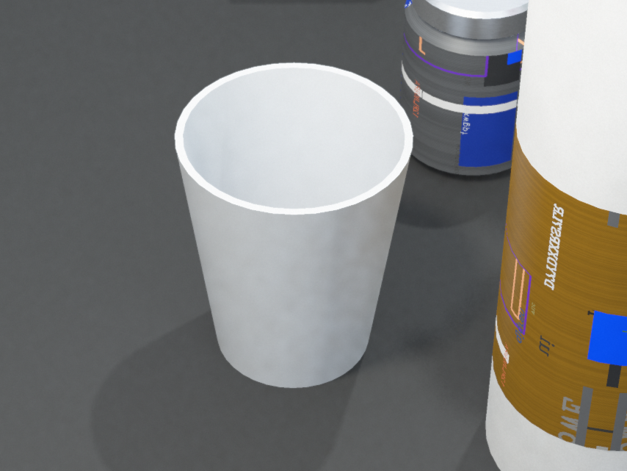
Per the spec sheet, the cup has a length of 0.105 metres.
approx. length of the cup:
0.105 metres
